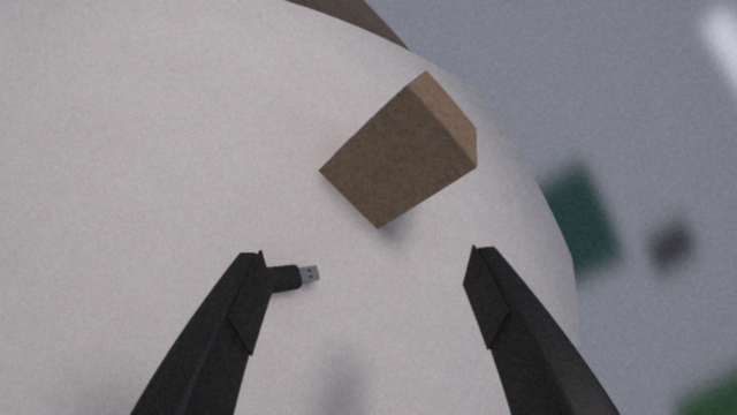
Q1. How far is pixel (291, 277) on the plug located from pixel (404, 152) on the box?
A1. The distance is about 0.095 meters.

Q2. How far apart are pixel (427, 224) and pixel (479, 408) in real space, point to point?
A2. Around 0.183 meters, point to point.

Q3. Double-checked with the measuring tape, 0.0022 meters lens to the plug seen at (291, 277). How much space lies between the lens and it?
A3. 0.0022 meters can't be right. It looks like about 0.127 meters.

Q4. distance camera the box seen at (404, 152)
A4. It's about 0.158 meters away.

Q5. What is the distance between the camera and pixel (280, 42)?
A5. 0.238 meters or so.

